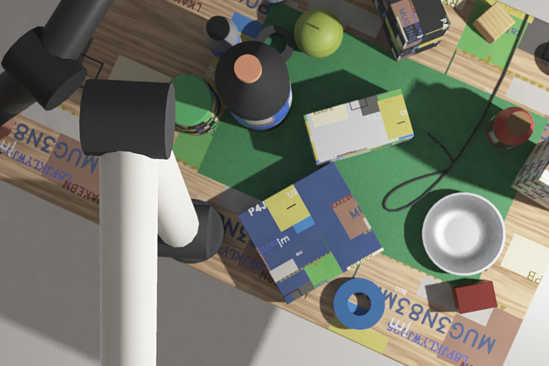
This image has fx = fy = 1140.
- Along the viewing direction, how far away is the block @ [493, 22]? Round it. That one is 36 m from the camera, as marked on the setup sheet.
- Roughly 1.5 m. The 36 m figure must have the wrong number or unit.
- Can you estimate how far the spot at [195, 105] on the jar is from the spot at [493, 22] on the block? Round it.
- ~0.4 m
